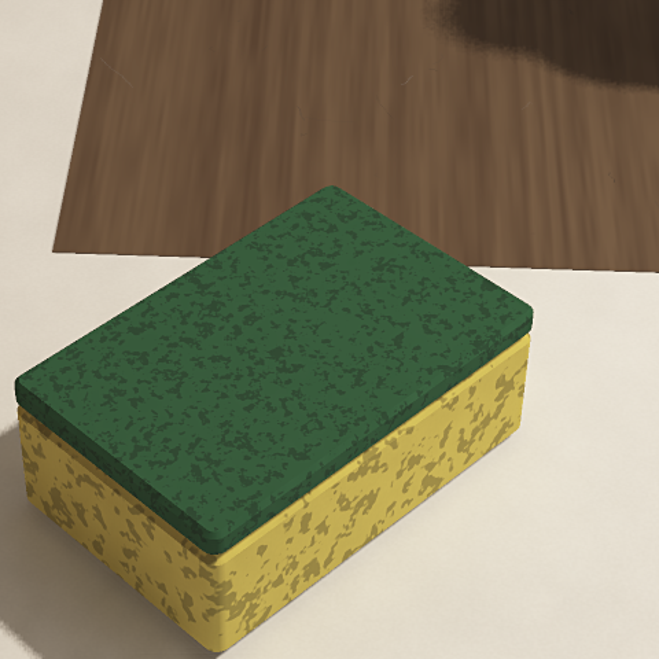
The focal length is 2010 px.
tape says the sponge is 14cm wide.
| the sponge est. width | 14cm. |
